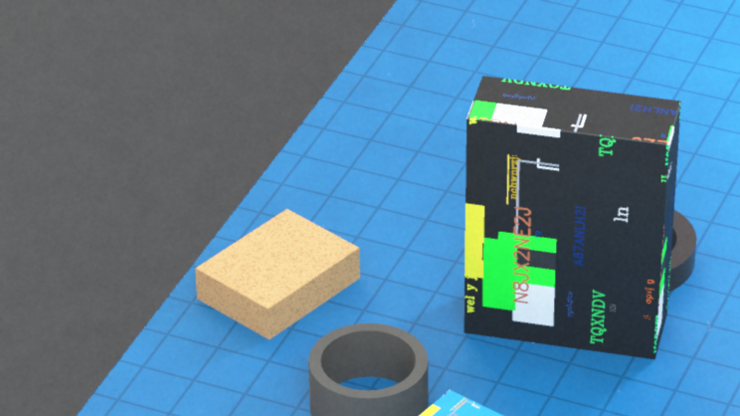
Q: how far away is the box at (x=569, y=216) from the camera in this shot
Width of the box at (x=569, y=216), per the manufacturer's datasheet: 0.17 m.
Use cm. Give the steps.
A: Real size = 17.0 cm (from the question)
Endpoints: (465, 210), (673, 224)
Size in pixels = sqrt((673 - 465)**2 + (224 - 210)**2) = 208 px
Focal length ~ 3140 px
Depth = focal length * real size / size in pixels = 3140 * 17.0 / 208 = 256.6 cm
